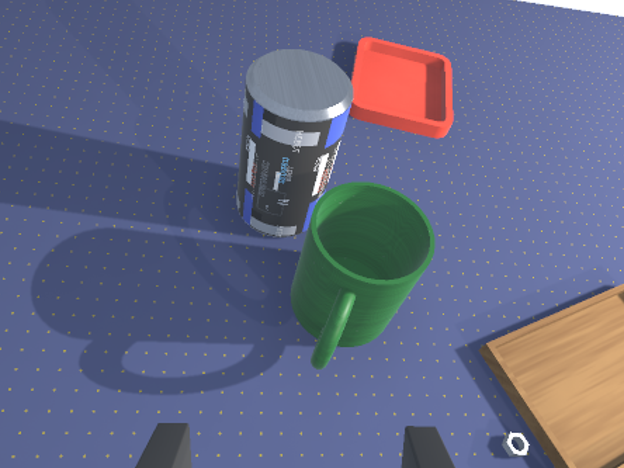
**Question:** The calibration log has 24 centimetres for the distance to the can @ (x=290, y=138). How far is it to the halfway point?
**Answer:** 12 centimetres

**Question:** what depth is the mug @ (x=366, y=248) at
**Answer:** 29.3 centimetres

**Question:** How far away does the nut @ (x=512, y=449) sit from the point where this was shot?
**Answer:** 25 centimetres

